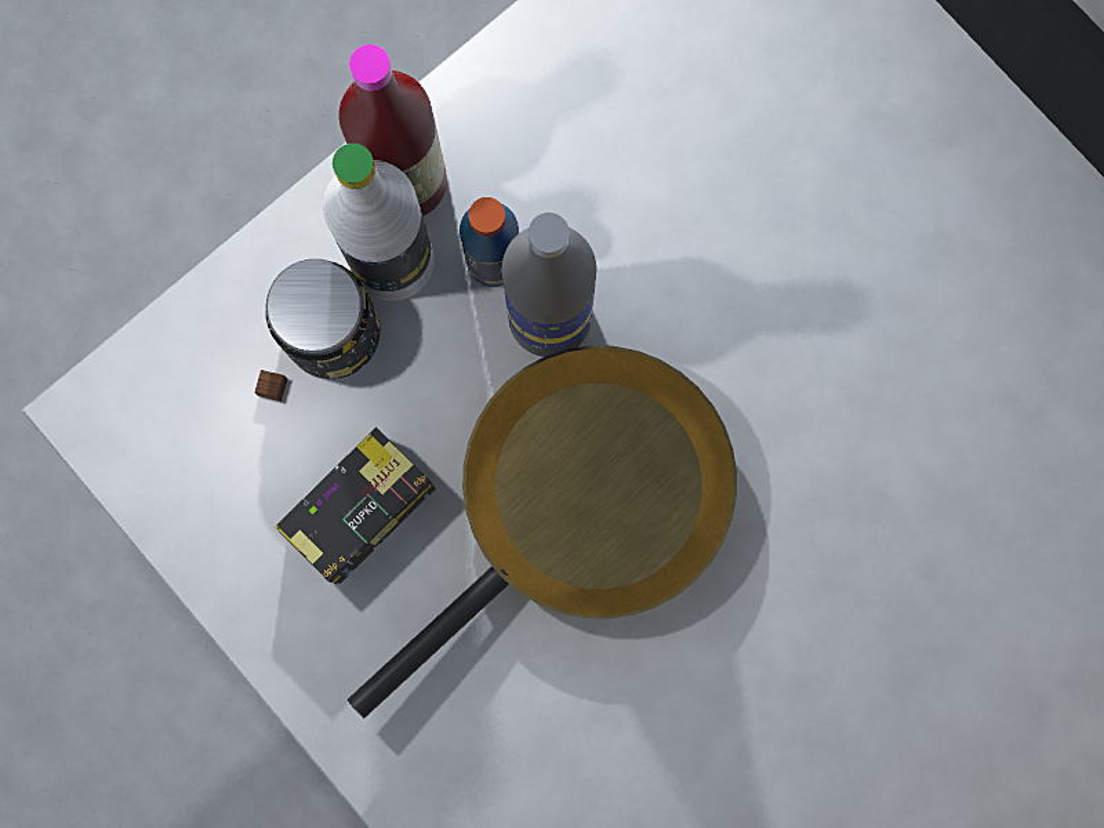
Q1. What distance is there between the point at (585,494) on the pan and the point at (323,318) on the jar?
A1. 1 ft

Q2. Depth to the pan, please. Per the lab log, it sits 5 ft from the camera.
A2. 5 ft

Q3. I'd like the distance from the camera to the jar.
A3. 5 ft

